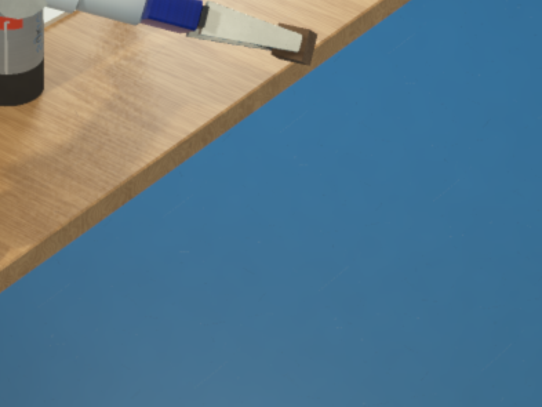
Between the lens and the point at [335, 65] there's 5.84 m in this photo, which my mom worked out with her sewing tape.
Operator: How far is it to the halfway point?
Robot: 2.92 m.
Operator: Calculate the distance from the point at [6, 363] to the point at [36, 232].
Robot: 1.21 m.
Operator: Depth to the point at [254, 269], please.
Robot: 5.37 m.
